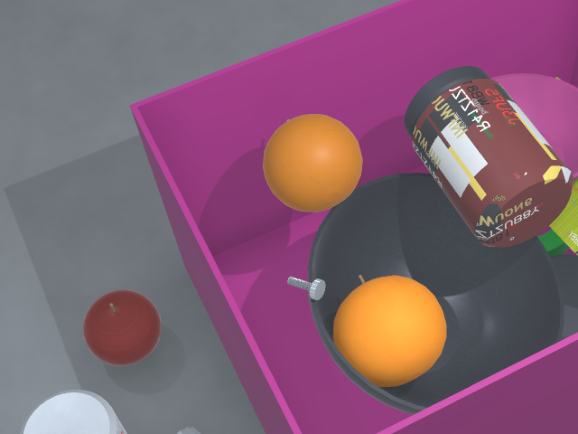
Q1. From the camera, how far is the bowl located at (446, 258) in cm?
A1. 82.1

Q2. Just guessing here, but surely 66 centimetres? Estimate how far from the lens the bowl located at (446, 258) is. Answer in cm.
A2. 82.1

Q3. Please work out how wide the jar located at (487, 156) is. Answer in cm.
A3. 7.7

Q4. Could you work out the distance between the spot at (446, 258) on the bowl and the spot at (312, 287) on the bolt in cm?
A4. 16.1

